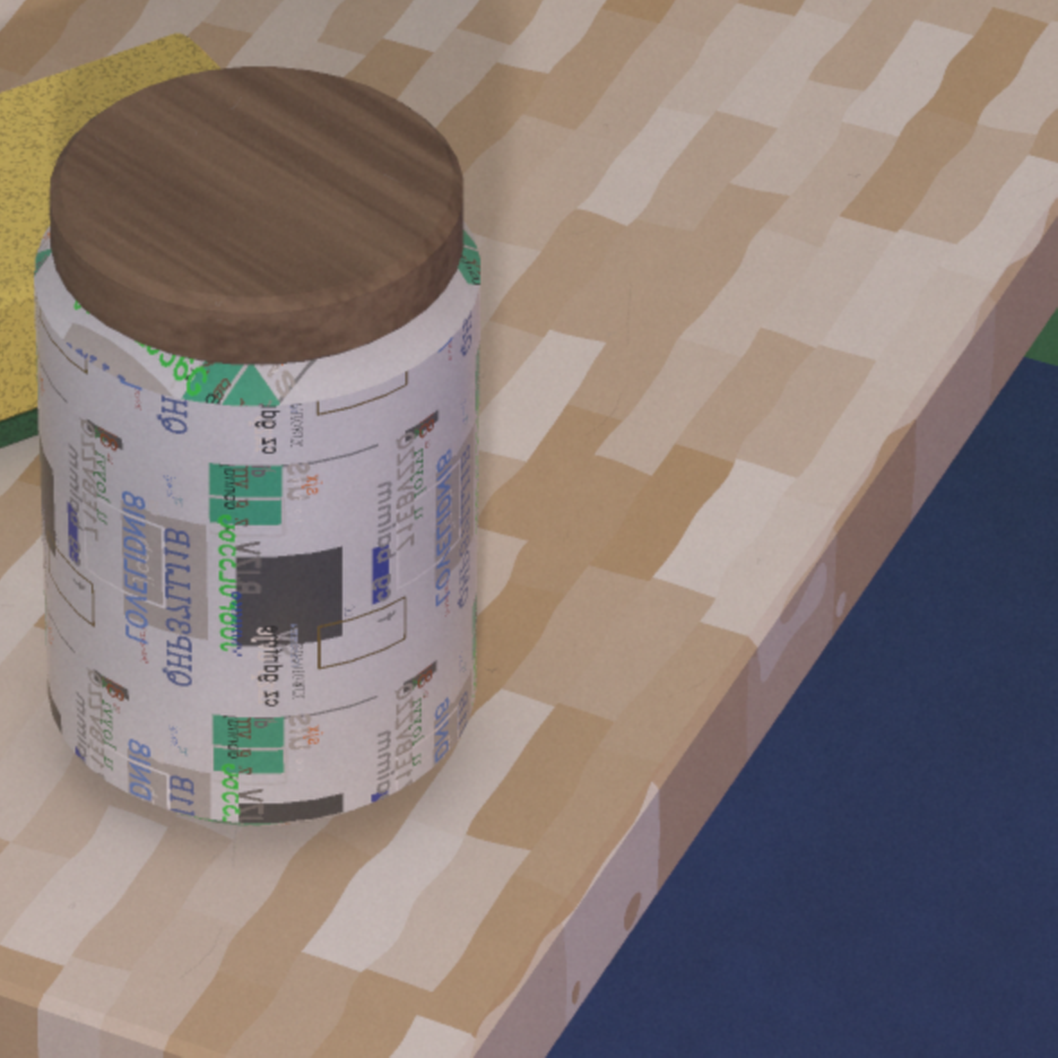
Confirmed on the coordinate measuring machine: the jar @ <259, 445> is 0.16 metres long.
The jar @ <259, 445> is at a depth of 1.49 metres.
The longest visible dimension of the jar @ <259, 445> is 0.16 metres.
